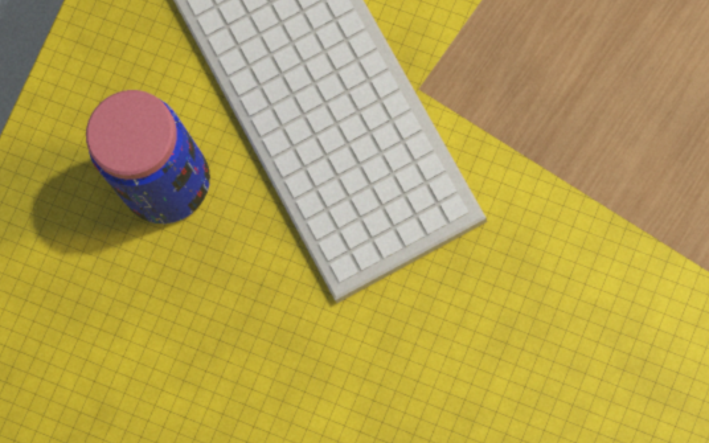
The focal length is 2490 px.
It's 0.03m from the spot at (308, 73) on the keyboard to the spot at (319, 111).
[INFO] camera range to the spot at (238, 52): 1.72m
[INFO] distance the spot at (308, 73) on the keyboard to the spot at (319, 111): 0.03m
